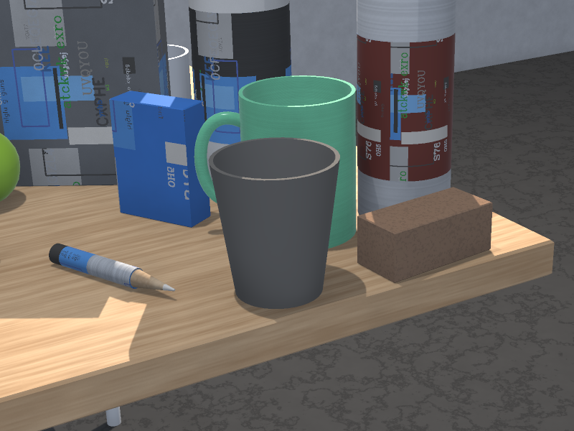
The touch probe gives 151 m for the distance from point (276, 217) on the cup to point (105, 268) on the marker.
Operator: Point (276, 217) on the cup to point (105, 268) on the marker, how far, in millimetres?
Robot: About 151 mm, going by the photo. Is 151 m a typo?
